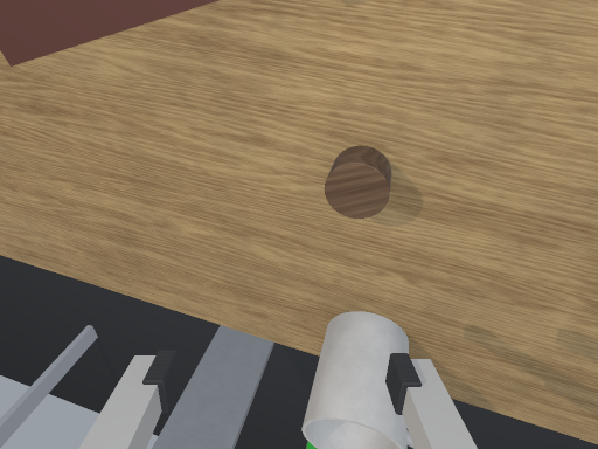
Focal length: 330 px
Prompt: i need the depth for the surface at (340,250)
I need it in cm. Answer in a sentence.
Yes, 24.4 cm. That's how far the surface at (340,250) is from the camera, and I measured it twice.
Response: The camera sees the surface at (340,250) at a depth of 24.4 cm.

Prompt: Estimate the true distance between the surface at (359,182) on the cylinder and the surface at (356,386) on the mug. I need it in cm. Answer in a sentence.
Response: A straight line from the surface at (359,182) on the cylinder to the surface at (356,386) on the mug would be 14.3 cm long.

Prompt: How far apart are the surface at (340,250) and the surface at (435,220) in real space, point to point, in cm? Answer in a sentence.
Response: The direct distance between the surface at (340,250) and the surface at (435,220) works out to 7 cm.

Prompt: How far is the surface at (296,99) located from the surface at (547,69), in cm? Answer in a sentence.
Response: Between the surface at (296,99) and the surface at (547,69), the distance is 12 cm.

